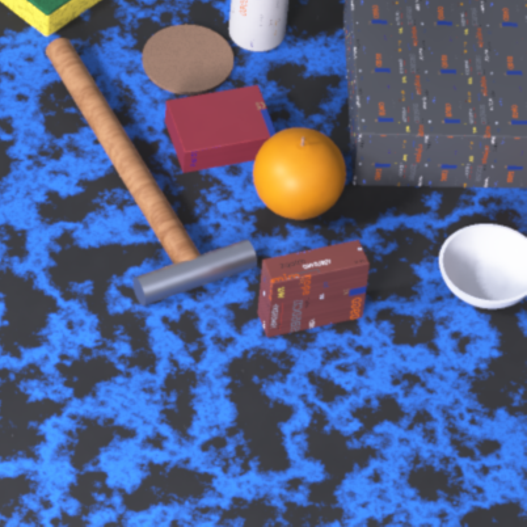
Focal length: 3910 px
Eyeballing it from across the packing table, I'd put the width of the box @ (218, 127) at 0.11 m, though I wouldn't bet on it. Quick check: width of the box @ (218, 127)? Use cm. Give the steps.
Depth ≈ 357.5 cm
Opposite edges: (171, 137), (270, 120)
Apparent size = √((270 − 171)² + (137 − 120)²) = 100 px
Physical size = depth × apparent size / focal length = 357.5 × 100 / 3910 = 9.1 cm
